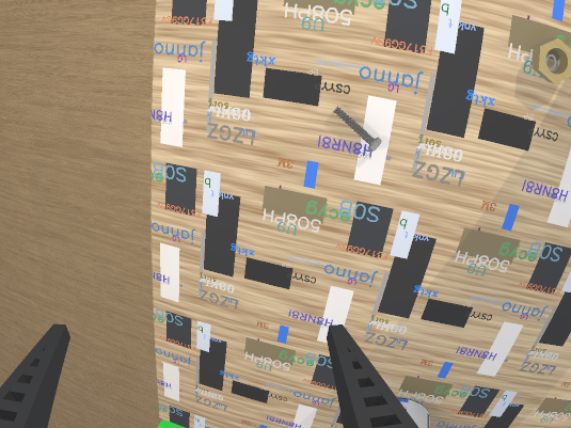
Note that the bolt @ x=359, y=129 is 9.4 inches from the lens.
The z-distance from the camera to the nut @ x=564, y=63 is 7.6 inches.
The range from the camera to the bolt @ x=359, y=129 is 9.4 inches.
